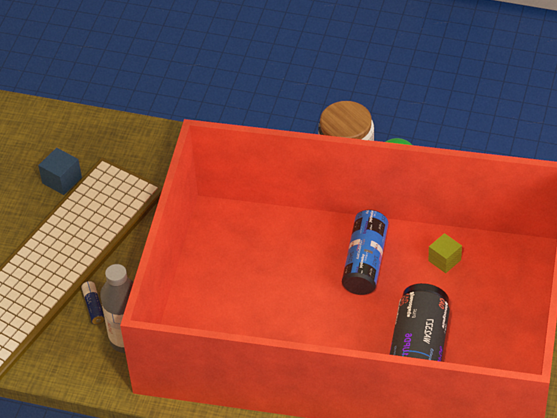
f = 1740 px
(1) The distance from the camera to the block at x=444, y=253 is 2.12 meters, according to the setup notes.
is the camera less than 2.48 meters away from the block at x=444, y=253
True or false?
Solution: True.
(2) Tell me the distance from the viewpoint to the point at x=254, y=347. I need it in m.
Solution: The range from the camera to the point at x=254, y=347 is 1.92 meters.
